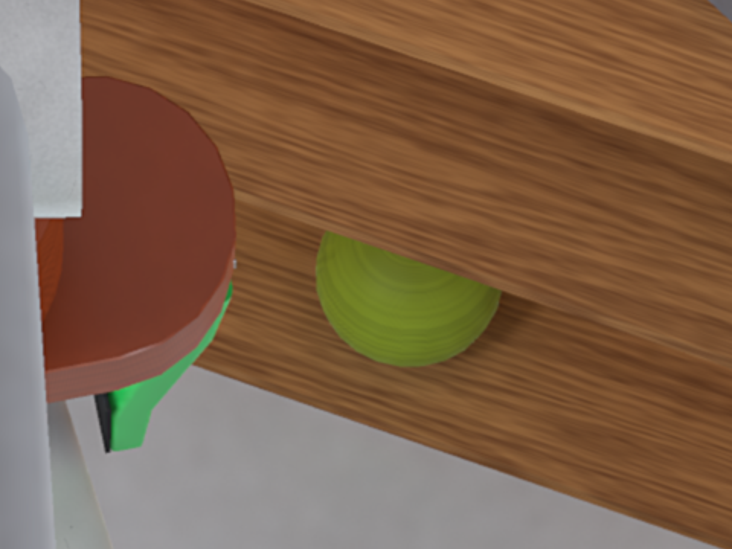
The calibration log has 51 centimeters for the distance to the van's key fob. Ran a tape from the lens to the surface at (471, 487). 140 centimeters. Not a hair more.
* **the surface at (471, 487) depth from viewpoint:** 140 centimeters
